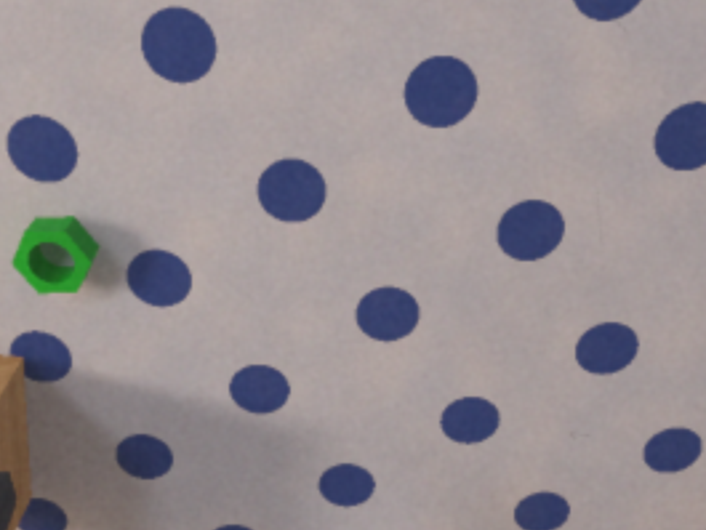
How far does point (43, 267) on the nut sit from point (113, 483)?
2.8 inches.
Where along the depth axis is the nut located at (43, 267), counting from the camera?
7.8 inches.
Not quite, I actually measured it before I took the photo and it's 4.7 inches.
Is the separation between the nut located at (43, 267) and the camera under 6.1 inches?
Yep.
